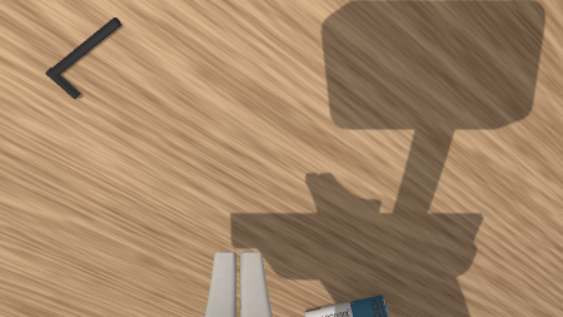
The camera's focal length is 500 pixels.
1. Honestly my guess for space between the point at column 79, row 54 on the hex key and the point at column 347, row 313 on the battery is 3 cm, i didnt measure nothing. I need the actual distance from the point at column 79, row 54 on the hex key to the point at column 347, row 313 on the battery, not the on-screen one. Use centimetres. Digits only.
22
